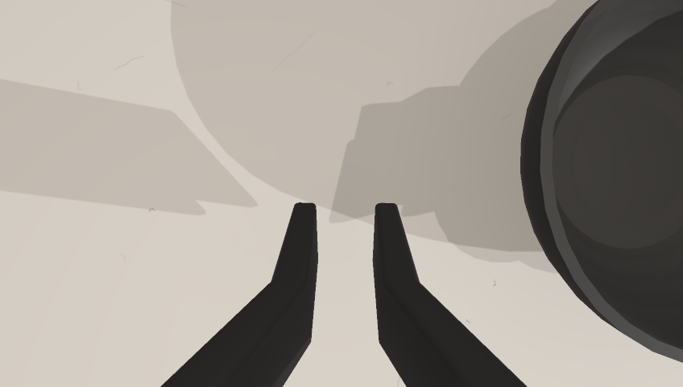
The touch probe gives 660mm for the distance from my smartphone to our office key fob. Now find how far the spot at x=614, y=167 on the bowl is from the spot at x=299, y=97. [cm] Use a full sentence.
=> As the crow flies, the spot at x=614, y=167 on the bowl to the spot at x=299, y=97 is 10.5 centimetres.
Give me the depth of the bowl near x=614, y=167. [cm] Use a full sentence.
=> The distance from the camera to the bowl near x=614, y=167 is 14.4 centimetres.
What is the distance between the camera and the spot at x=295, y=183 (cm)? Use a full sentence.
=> Measured from the camera, the spot at x=295, y=183 is 13.7 centimetres away.
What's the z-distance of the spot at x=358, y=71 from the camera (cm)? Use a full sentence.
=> The spot at x=358, y=71 has a depth from the camera of 13.8 centimetres.
